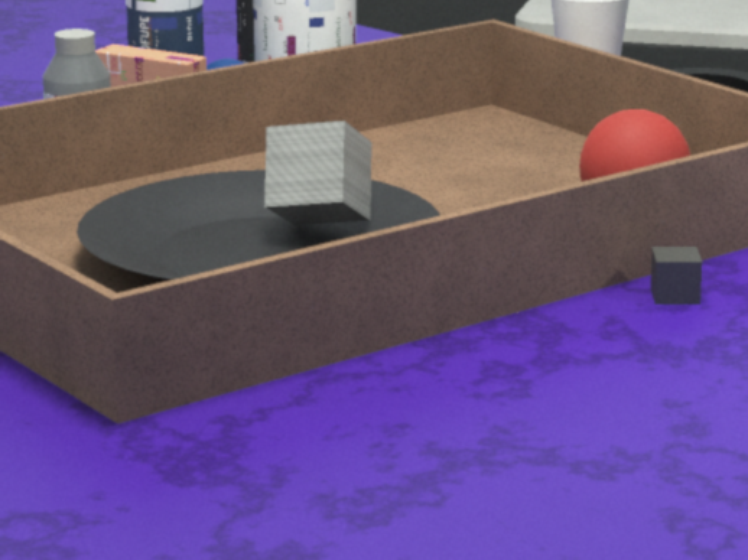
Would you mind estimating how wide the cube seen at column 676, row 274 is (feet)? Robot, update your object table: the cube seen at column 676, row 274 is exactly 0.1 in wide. Roughly 0.1 feet. The 0.1 in figure must have the wrong number or unit.
